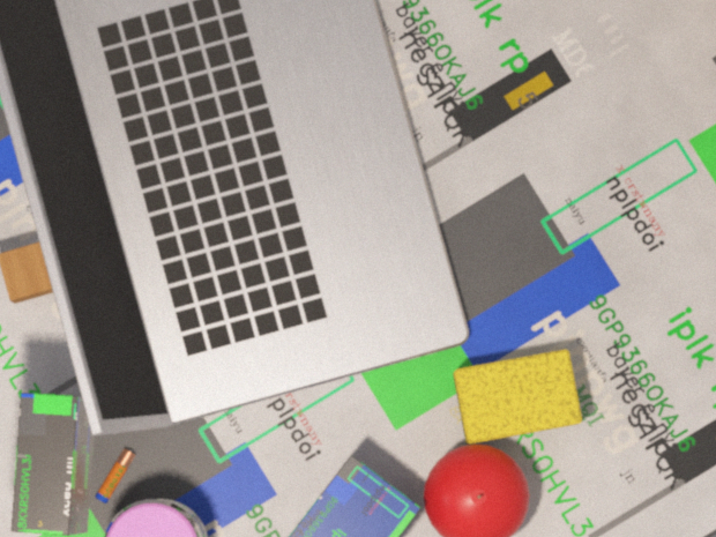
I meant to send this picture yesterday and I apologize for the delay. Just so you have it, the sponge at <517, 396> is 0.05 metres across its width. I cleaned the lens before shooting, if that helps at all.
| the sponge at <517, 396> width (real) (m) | 0.05 |
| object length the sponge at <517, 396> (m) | 0.08 |
